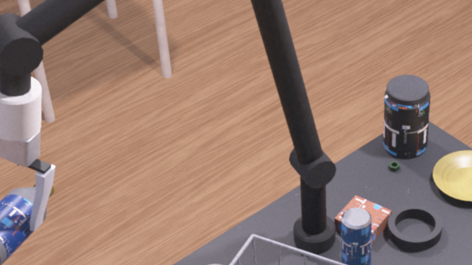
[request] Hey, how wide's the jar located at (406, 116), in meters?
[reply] 0.09 meters
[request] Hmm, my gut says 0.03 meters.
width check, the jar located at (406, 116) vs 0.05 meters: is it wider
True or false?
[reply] True
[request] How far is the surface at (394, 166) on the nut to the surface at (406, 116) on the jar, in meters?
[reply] 0.11 meters
